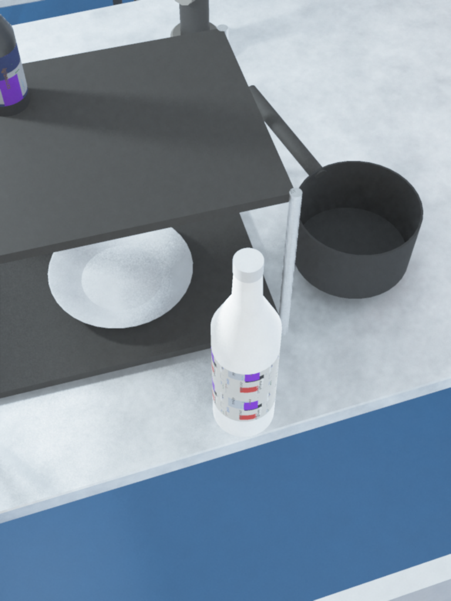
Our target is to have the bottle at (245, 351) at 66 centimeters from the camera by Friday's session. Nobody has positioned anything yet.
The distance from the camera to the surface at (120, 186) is 92.2 centimeters.
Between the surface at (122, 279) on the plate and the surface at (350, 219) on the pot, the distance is 34.2 centimeters.
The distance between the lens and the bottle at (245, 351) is 89.2 centimeters.
